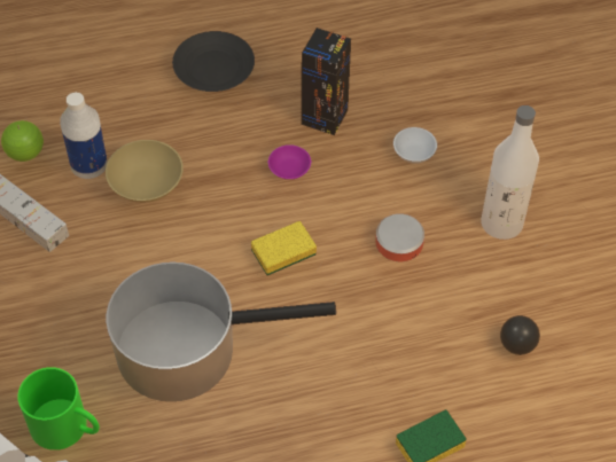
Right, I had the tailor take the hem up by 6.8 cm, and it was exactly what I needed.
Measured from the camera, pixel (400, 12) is 263 cm away.
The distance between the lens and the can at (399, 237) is 226 cm.
